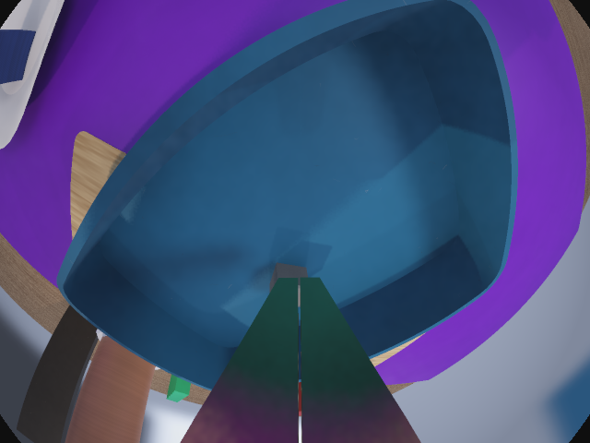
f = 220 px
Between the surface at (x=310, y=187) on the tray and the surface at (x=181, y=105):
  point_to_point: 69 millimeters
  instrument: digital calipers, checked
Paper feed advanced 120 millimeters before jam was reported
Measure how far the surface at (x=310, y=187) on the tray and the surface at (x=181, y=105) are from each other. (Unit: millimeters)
69 millimeters

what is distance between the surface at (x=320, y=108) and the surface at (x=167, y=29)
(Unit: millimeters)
Straight line: 79 millimeters.

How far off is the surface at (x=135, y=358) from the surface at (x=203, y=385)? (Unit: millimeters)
79 millimeters

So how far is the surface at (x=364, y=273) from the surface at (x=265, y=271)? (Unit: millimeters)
It comes to 62 millimeters.

